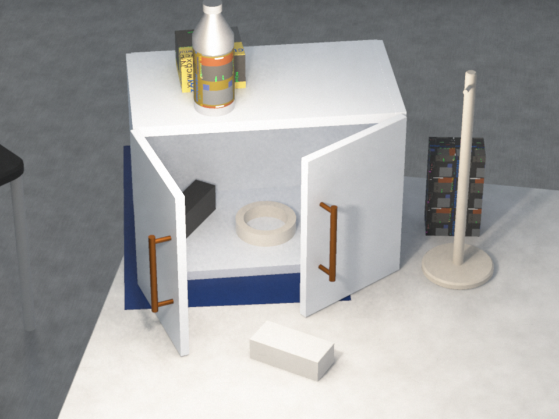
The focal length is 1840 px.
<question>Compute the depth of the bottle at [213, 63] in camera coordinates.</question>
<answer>roughly 2.86 m</answer>
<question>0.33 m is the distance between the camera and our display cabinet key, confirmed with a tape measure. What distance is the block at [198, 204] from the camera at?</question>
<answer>roughly 3.13 m</answer>
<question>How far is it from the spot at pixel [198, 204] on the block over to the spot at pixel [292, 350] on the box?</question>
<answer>roughly 0.4 m</answer>
